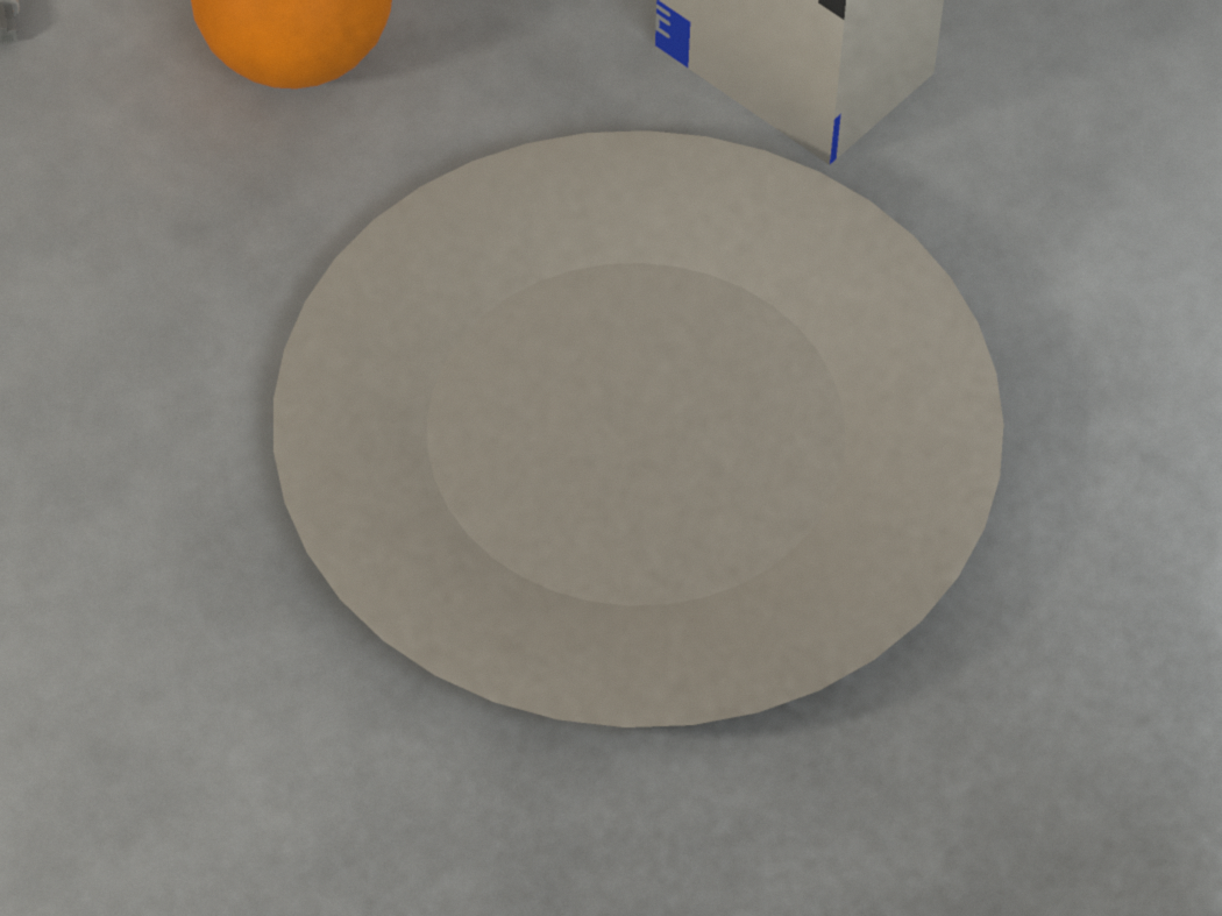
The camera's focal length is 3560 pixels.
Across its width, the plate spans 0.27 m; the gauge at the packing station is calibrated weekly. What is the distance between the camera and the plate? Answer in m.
The camera sees the plate at a depth of 1.33 m.

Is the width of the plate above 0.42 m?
nope

